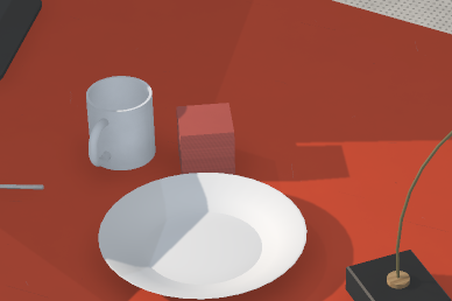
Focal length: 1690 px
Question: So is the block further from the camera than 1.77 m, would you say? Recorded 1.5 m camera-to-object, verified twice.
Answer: Nope

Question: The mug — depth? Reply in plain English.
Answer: That's 1.51 m.

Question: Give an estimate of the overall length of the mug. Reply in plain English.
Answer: 0.09 m.

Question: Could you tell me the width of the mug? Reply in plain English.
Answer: 0.06 m wide.

